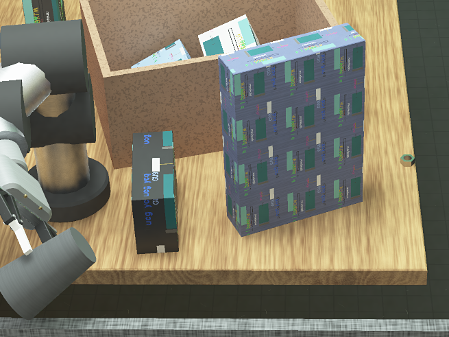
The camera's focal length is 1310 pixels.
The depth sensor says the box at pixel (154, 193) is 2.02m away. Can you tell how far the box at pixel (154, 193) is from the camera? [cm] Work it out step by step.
Depth = 202.0 cm (from the question)
Answer: 202.0 cm
